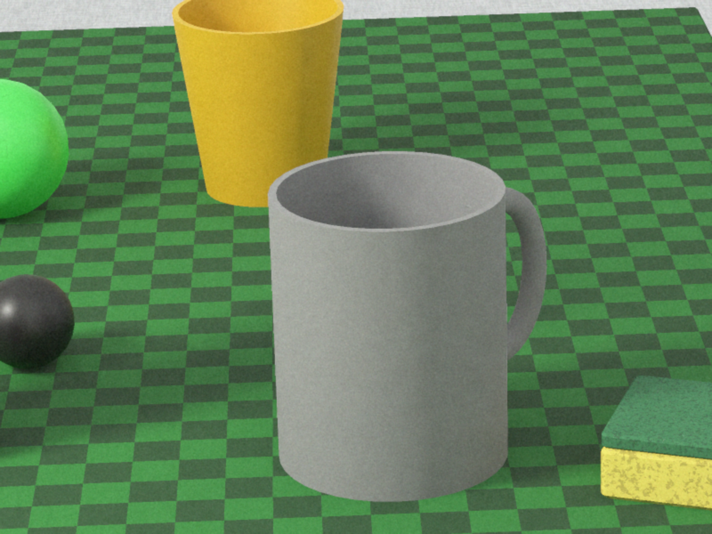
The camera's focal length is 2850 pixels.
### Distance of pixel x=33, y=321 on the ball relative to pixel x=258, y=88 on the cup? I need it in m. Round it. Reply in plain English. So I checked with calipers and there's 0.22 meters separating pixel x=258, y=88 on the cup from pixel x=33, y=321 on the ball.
It's 0.22 meters.

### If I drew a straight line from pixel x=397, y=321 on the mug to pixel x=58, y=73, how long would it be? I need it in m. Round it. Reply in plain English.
I get 0.59 meters.

